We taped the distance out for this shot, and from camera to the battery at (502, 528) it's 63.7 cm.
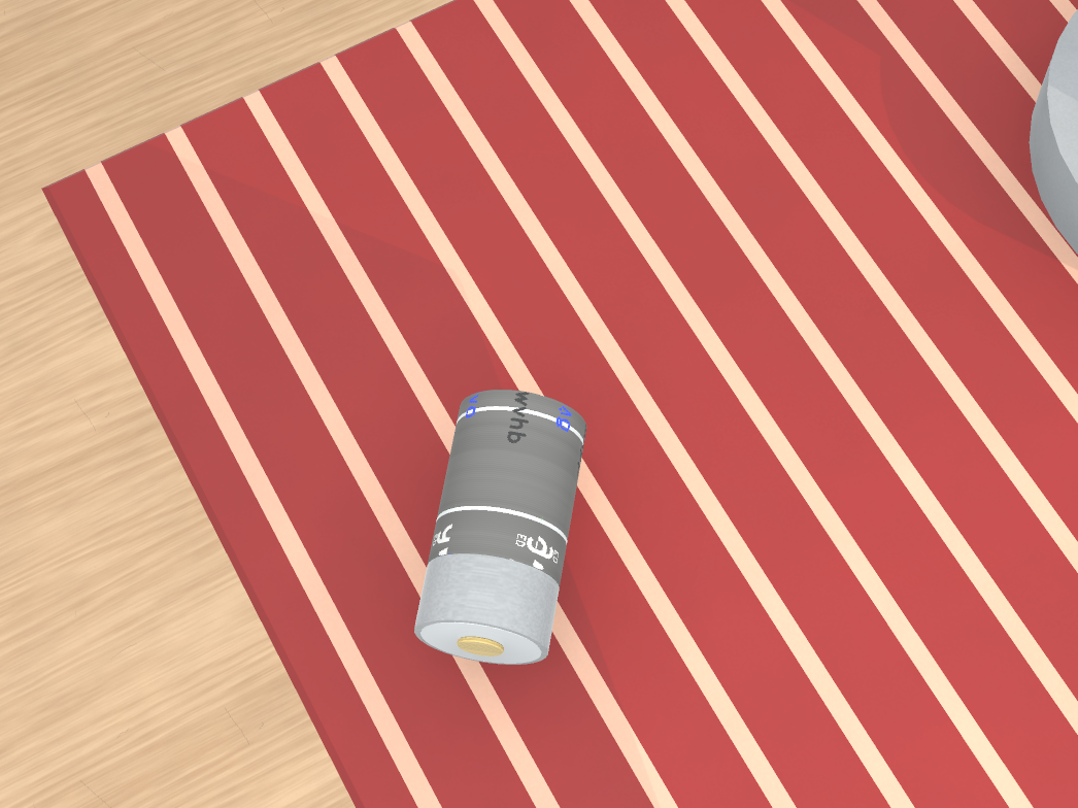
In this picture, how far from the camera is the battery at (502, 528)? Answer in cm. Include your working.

Depth ~ 63.7 cm (as stated)
No estimate is needed, so the answer is 63.7 cm.
